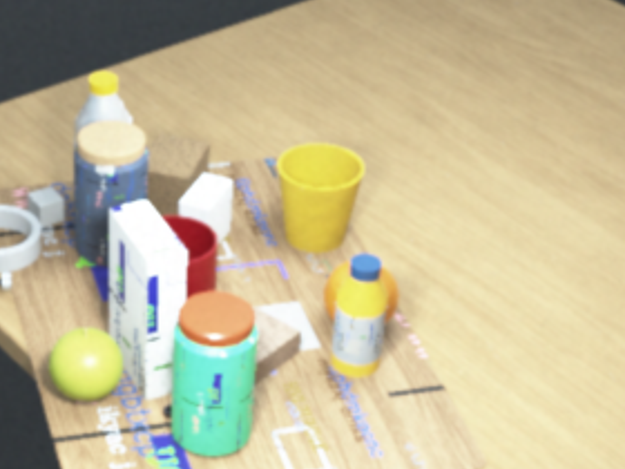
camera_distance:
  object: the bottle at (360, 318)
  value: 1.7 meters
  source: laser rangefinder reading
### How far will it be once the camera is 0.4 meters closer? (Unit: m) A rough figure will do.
1.3 meters

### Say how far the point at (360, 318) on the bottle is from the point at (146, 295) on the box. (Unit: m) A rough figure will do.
roughly 0.2 meters

